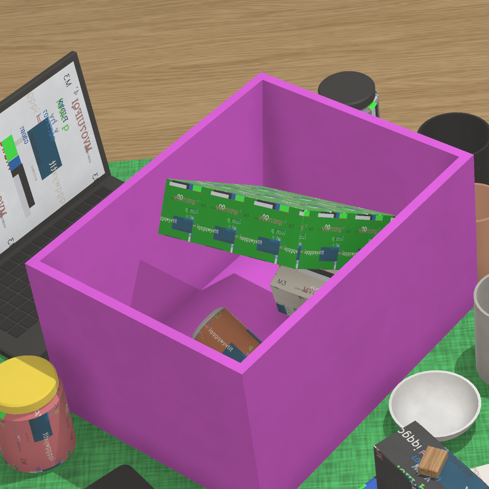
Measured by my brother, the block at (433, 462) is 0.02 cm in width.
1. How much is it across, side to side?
I think there's been a mix-up: it looks like 0.02 meters, not 0.02 cm.
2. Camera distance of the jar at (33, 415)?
1.88 meters
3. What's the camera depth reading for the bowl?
1.94 meters
